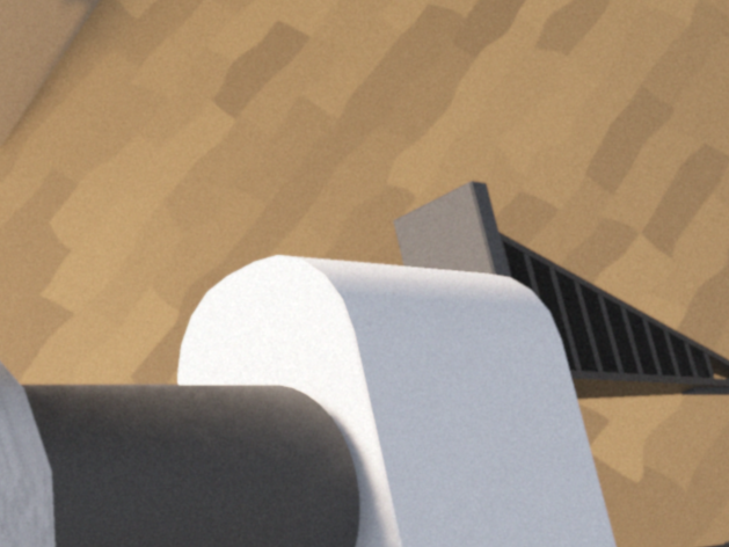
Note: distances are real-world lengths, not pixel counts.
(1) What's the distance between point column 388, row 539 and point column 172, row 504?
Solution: 4 cm
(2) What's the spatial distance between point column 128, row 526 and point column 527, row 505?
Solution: 9 cm
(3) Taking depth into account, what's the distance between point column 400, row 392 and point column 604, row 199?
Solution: 144 cm
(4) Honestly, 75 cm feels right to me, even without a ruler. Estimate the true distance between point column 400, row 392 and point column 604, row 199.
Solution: 144 cm
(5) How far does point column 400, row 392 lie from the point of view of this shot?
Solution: 24 cm
